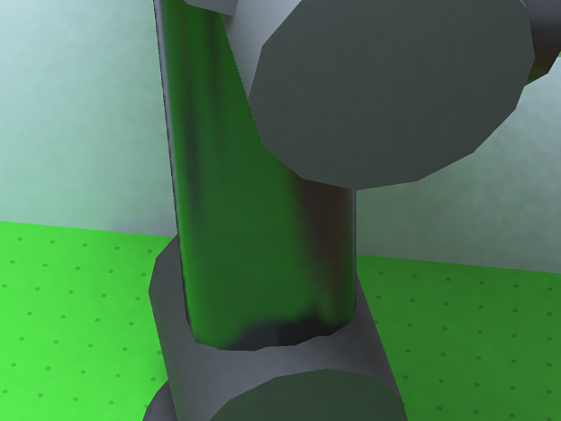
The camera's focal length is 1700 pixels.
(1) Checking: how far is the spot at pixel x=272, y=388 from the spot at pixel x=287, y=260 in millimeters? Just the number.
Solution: 62
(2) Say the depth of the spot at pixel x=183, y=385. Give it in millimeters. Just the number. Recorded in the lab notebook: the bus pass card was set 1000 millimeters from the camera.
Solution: 765
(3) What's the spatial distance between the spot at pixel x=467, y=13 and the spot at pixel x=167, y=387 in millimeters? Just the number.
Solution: 352
